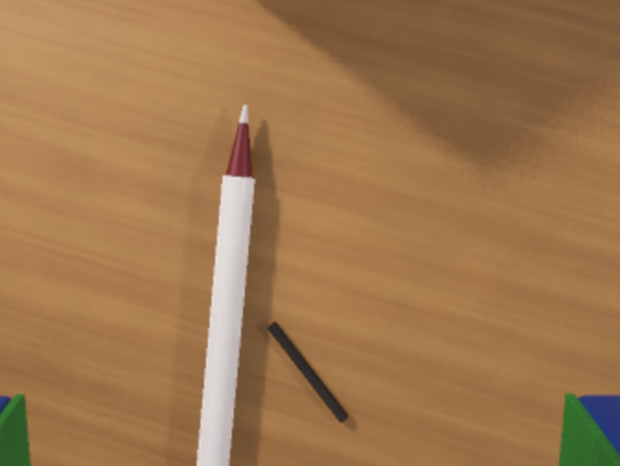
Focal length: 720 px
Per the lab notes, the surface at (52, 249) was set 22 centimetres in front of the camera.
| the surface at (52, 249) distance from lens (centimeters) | 22 |
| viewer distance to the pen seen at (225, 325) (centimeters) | 21 |
